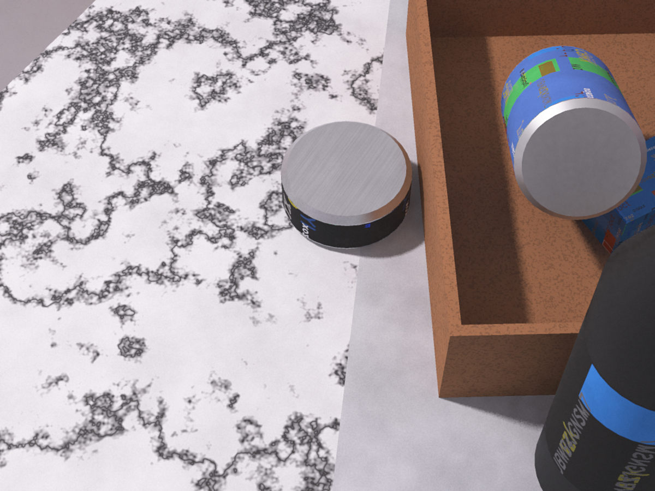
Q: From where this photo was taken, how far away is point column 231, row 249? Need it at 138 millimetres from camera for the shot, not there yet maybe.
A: ~716 millimetres
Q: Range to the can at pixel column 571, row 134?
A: ~610 millimetres
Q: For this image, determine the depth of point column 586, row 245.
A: ~713 millimetres
